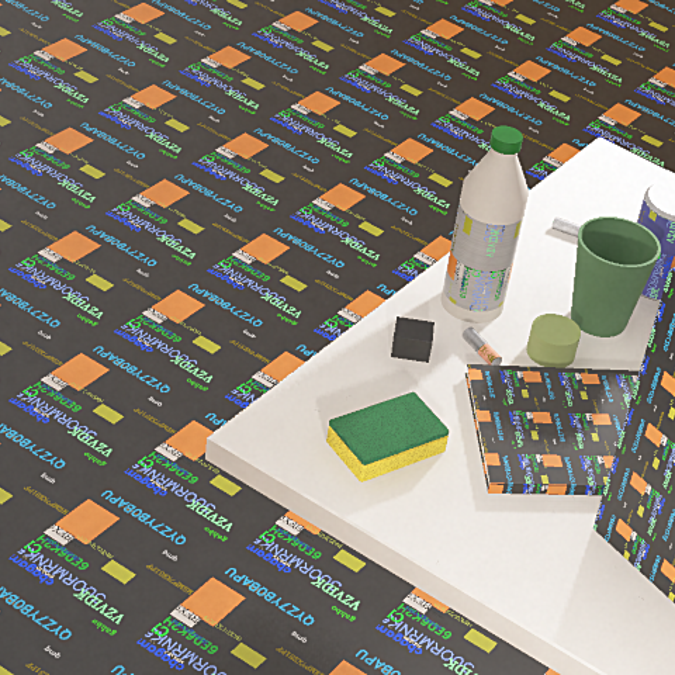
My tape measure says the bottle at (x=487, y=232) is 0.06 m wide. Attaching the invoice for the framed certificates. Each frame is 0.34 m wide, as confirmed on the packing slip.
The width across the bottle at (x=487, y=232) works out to 0.06 m.
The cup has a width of 0.07 m.
